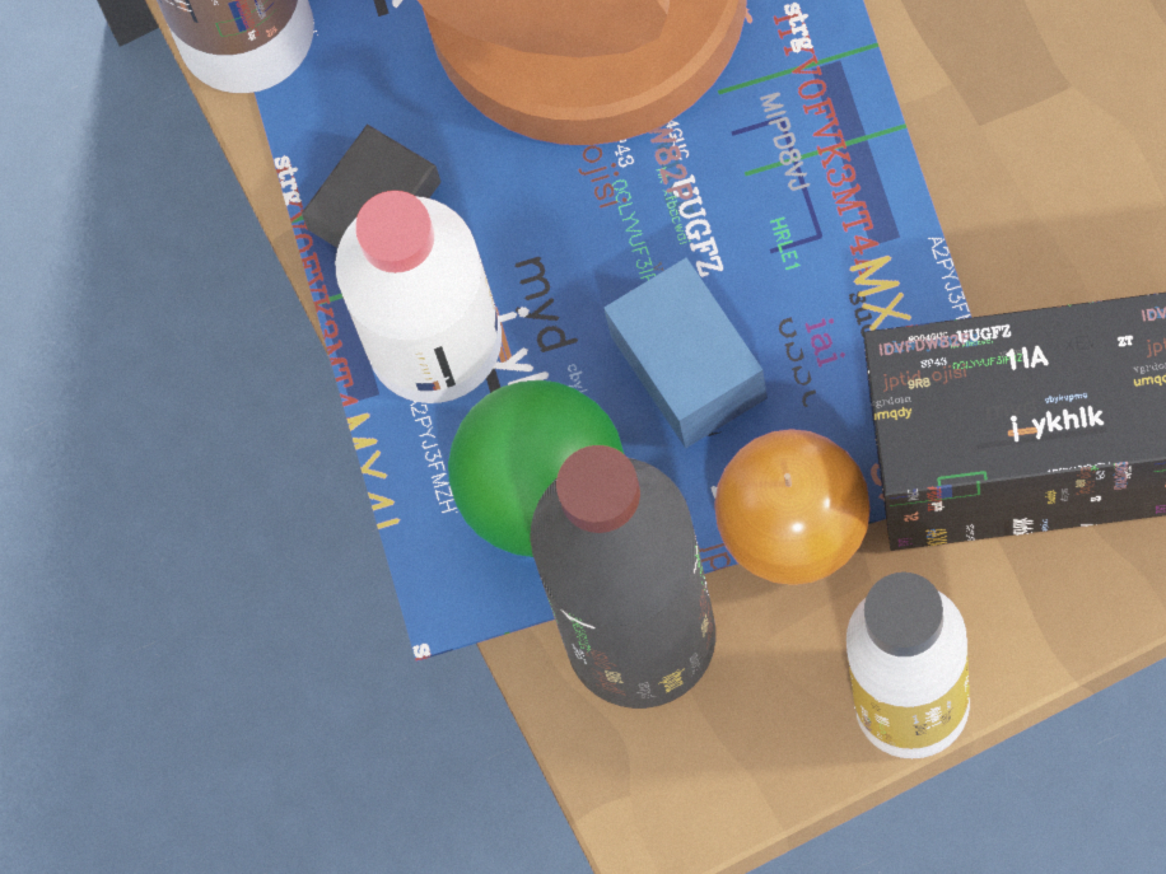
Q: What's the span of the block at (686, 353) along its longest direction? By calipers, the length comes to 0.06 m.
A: 0.06 m
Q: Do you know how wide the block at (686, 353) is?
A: 0.04 m
